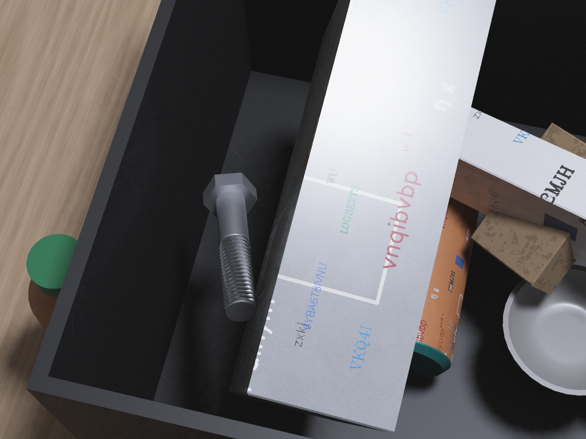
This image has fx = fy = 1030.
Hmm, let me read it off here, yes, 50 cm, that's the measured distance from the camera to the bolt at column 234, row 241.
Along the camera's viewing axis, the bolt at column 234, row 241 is 50 cm out.
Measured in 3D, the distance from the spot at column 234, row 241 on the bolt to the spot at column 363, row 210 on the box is 11.1 cm.
